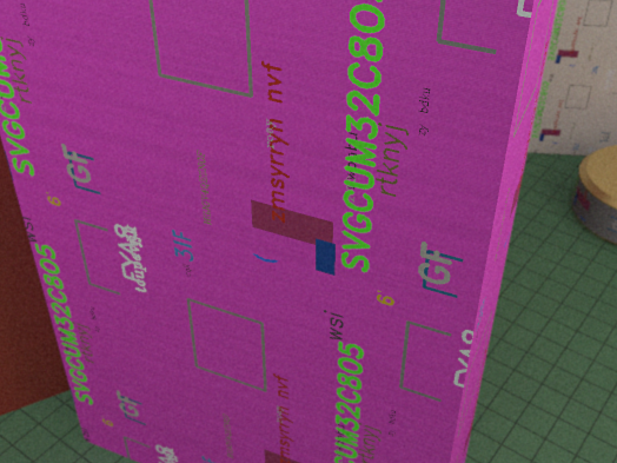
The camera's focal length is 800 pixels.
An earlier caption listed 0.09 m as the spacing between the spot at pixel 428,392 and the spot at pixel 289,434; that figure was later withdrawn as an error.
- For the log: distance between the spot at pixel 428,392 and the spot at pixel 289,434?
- 0.076 m.
